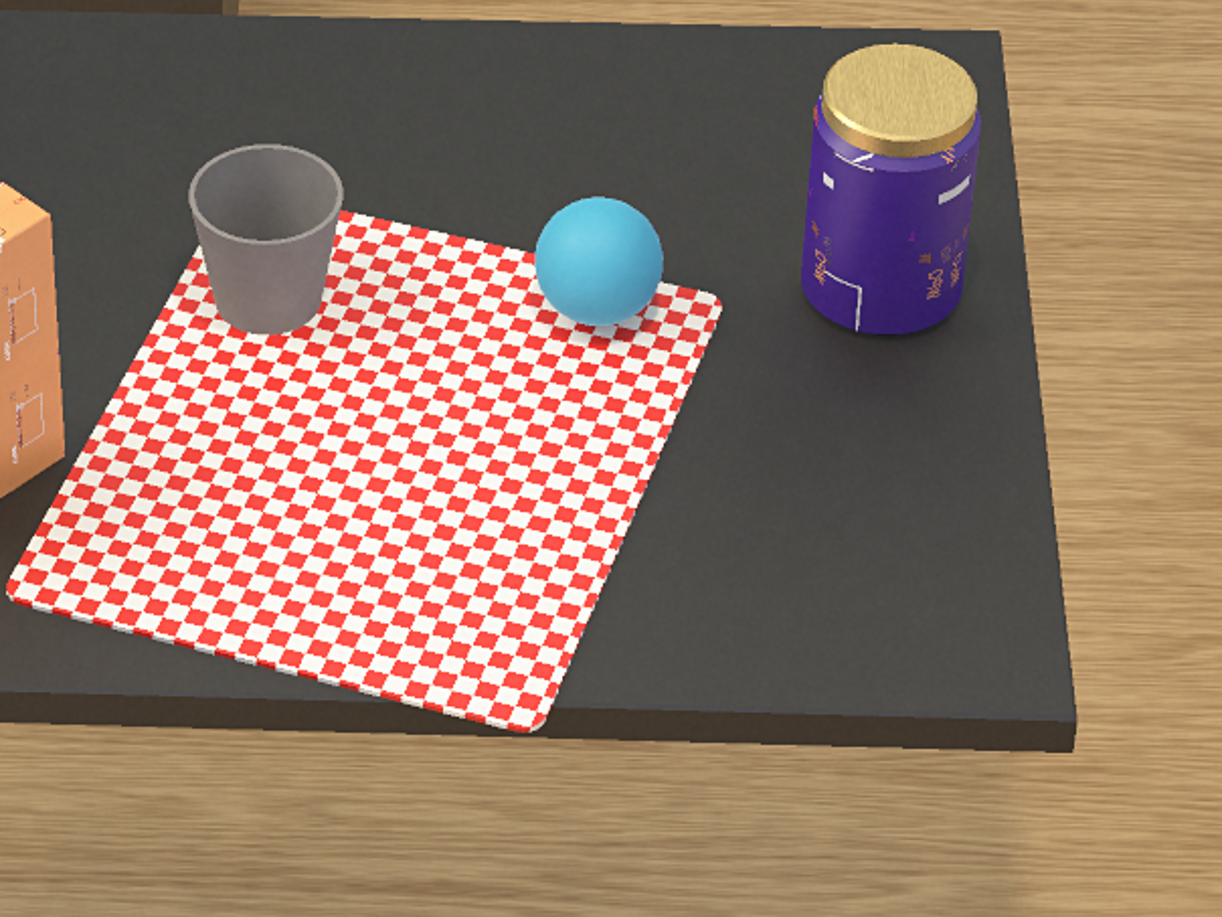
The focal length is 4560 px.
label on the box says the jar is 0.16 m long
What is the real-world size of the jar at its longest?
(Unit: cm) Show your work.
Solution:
Real span ≈ 16.0 cm (your figure)
So the length is 16.0 cm.
